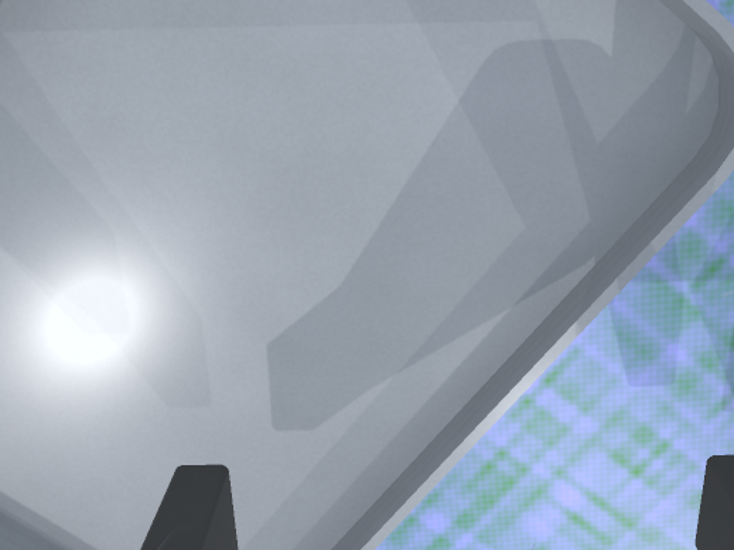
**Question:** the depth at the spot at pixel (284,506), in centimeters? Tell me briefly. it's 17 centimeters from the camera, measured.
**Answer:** The stated value is 17 centimeters.

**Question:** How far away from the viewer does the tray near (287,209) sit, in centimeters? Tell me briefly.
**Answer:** The camera is 15 centimeters from the tray near (287,209).

